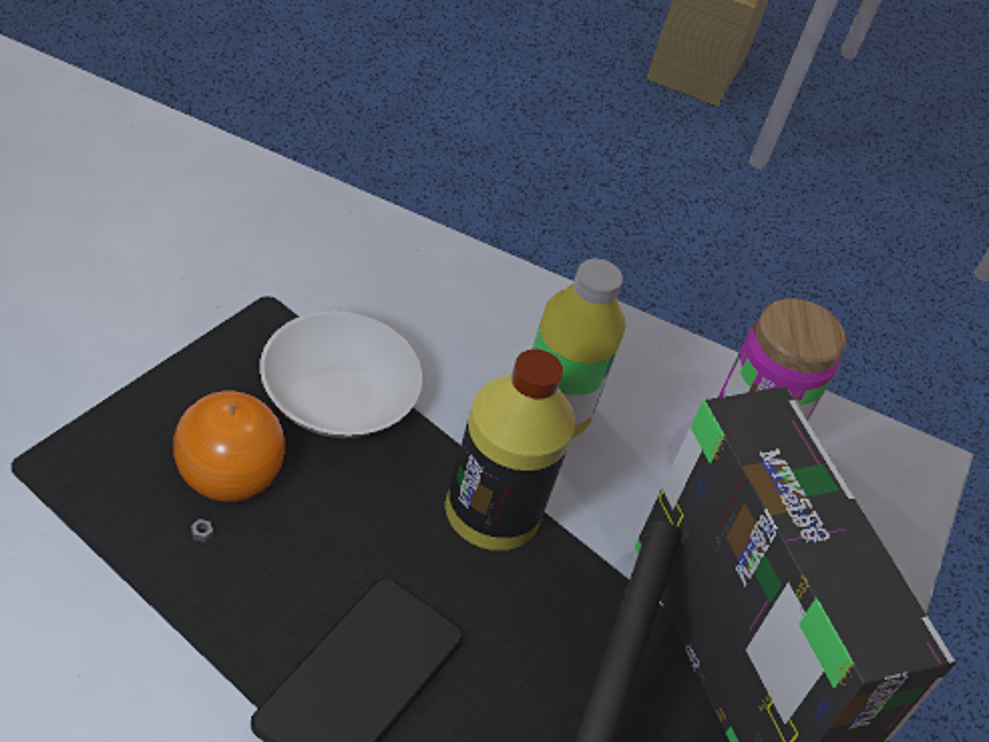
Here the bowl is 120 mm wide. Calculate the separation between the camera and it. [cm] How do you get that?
Actual size = 12.0 cm (given)
Edge pixels: (262, 375), (421, 375)
Size in the image = 421 - 262 = 159 px
Focal length ≈ 1470 px
Depth = focal length * actual size / size in the image = 1470 * 12.0 / 159 = 110.9 cm
